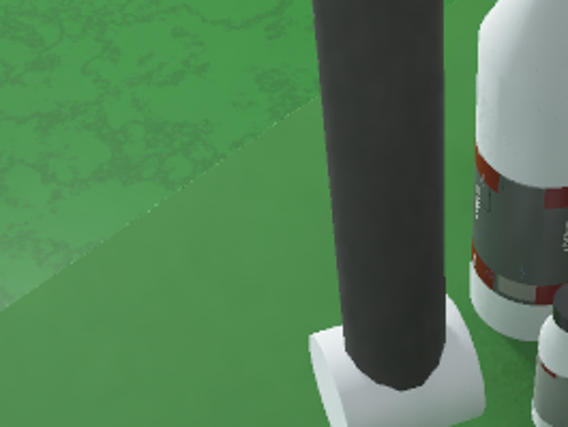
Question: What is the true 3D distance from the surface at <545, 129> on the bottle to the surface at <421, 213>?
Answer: 0.182 m.

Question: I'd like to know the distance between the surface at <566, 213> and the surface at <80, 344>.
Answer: 0.345 m.

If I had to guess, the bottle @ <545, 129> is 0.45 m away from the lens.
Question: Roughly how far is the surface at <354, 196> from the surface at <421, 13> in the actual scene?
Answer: 0.106 m.

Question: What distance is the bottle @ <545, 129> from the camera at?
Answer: 0.794 m.

